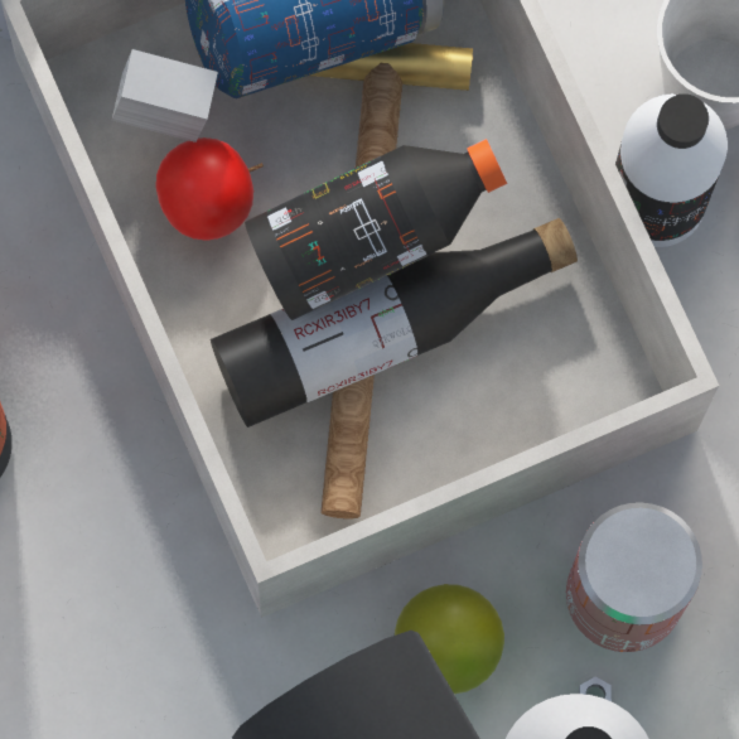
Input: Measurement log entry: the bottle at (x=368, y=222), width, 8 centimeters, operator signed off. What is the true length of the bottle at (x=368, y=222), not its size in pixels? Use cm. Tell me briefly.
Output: 19 centimeters end to end.
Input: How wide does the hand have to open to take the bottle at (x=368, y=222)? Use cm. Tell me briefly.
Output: According to the information above, 8 centimeters.
